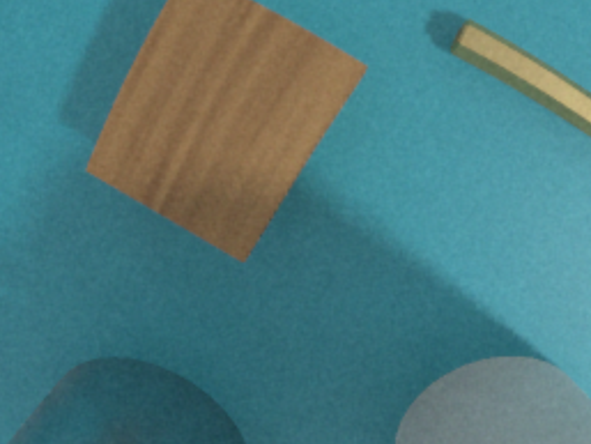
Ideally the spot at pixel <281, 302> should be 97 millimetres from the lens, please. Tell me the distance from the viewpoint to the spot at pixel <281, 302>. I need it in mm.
Roughly 111 millimetres from the viewpoint.
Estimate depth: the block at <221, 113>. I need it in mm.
Somewhere near 79 millimetres.
